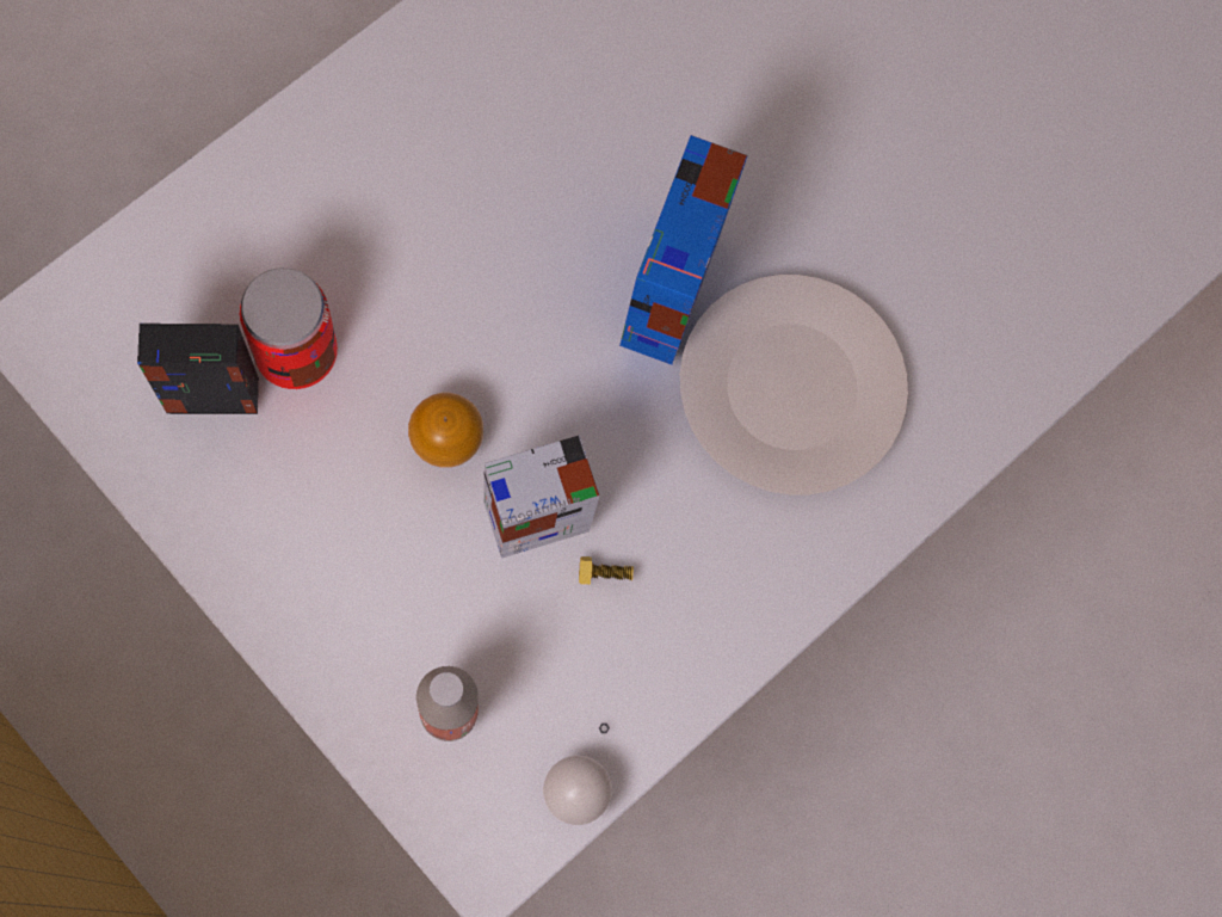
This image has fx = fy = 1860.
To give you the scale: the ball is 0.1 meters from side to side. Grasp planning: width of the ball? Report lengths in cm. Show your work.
True size ≈ 10.0 cm (your figure)
Answer: 10.0 cm
